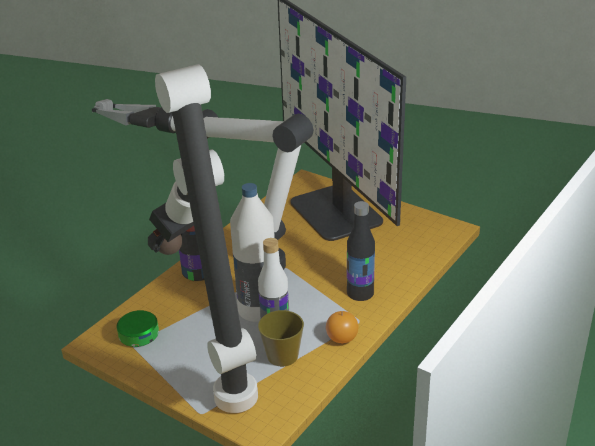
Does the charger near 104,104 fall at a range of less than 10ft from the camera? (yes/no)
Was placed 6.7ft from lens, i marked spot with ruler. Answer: Yes.
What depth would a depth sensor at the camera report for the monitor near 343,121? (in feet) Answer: 6.5
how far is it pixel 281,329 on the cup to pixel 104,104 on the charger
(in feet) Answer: 2.4
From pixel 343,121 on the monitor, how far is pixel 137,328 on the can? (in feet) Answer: 2.2
